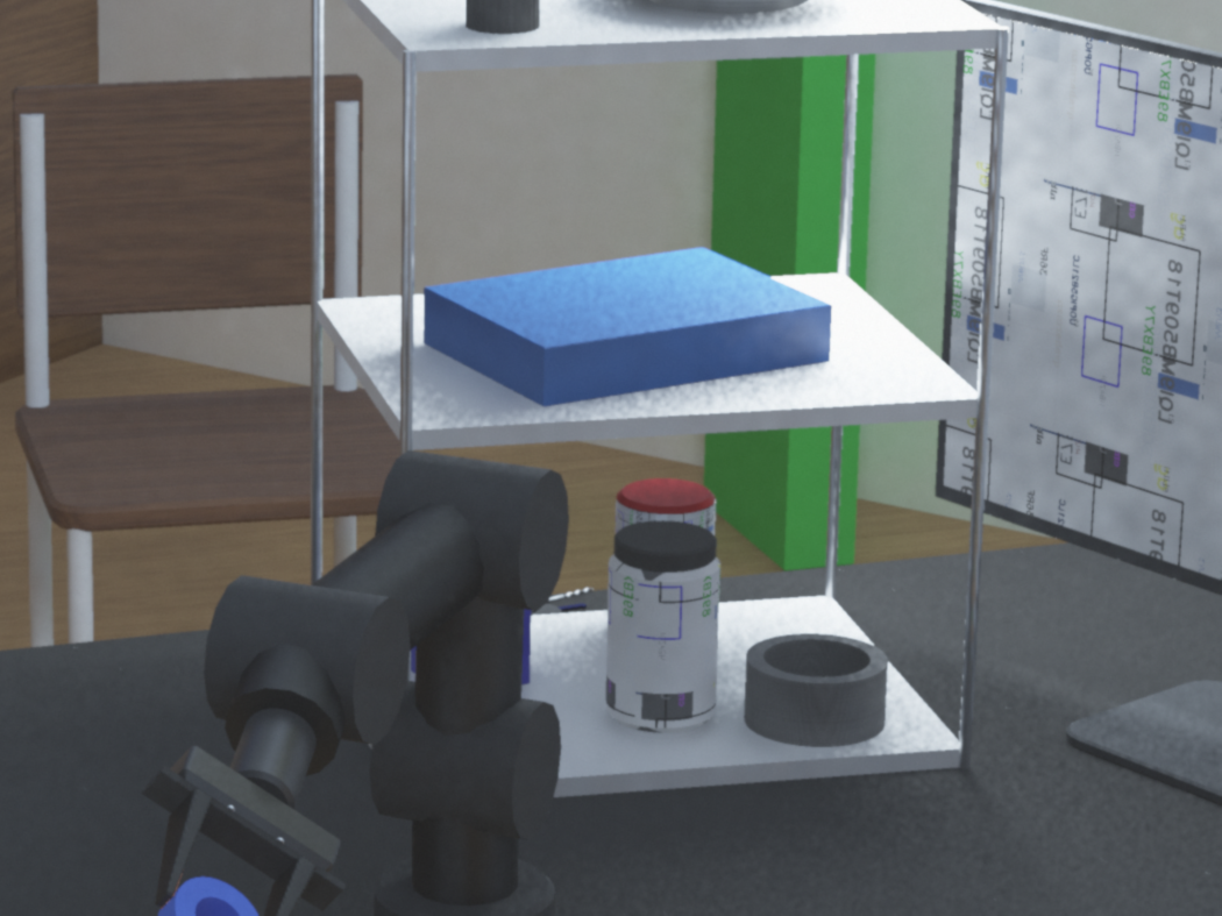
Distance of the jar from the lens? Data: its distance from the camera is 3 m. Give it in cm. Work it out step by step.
Depth = 300.0 cm, as given
So the depth is 300.0 cm.
